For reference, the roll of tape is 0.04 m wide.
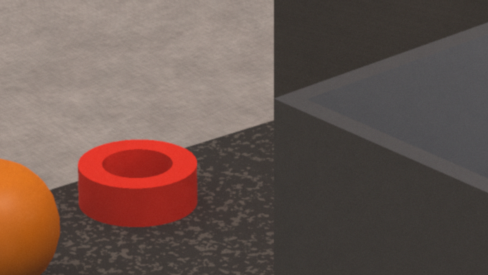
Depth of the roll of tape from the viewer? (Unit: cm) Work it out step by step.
True size = 4.0 cm (given)
Edge pixels: (78, 183), (196, 183)
Size in pixels = 196 - 78 = 118 px
Focal length: about 3970 px
Depth = focal length * true size / size in pixels = 3970 * 4.0 / 118 = 134.6 cm
